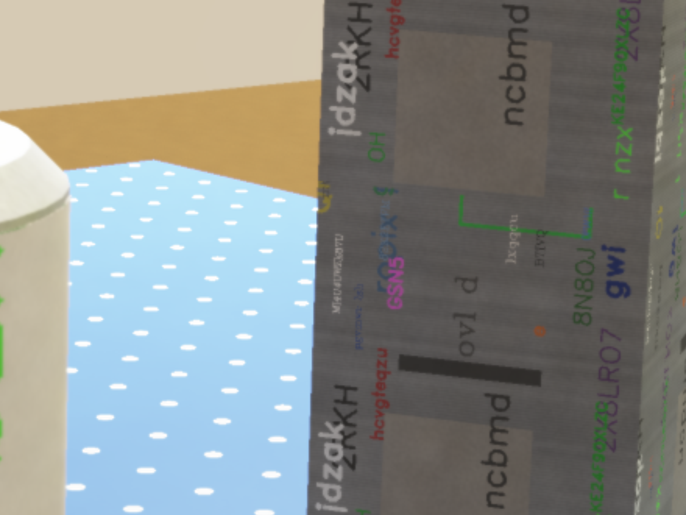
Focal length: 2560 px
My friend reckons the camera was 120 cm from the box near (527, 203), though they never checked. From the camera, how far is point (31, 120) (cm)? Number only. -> 545.9
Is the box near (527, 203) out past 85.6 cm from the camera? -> no
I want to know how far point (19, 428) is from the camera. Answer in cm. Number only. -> 24.7
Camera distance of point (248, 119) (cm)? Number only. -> 558.2
